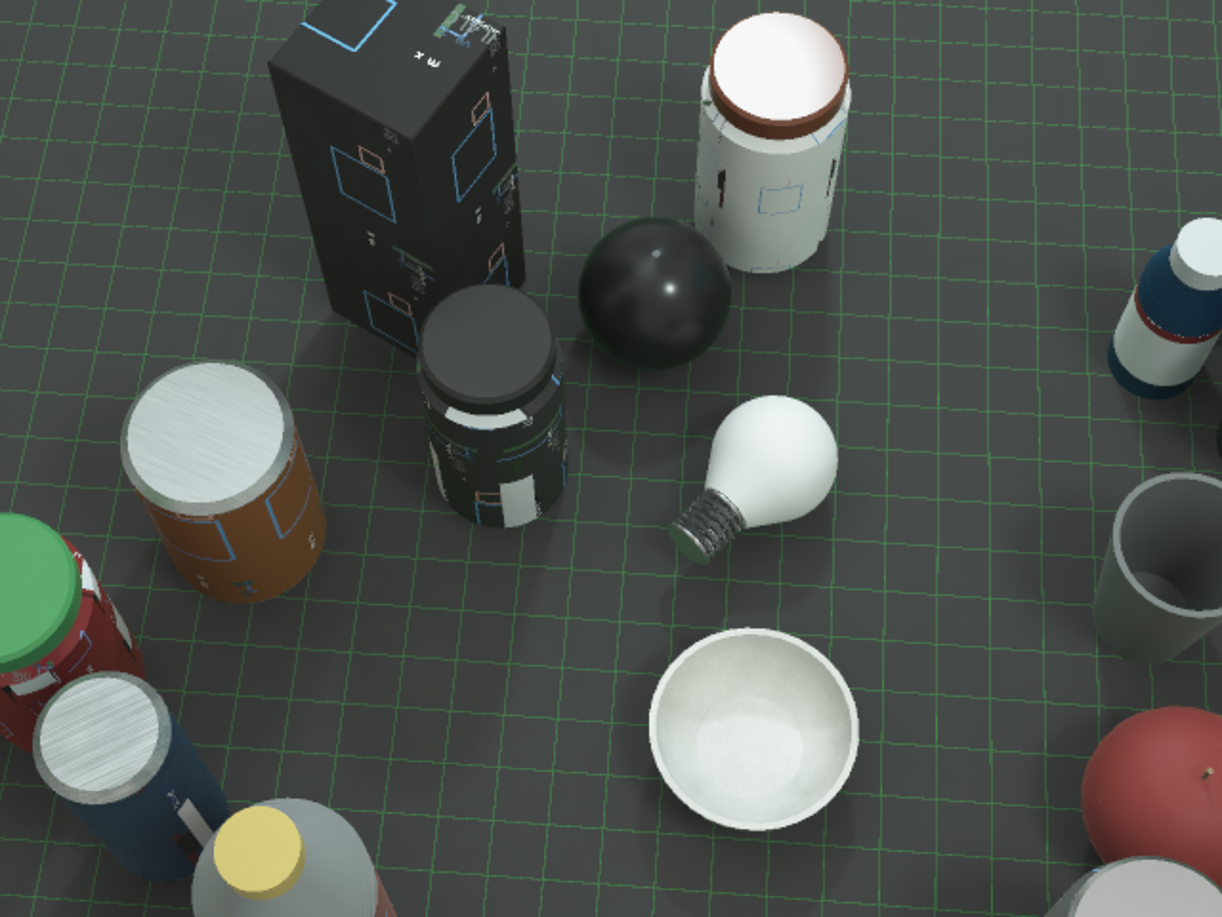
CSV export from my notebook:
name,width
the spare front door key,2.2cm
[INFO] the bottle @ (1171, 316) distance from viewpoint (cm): 89.5
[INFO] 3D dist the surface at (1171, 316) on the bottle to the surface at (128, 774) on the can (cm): 49.9
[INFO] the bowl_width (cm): 9.1
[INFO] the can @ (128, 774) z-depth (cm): 74.4
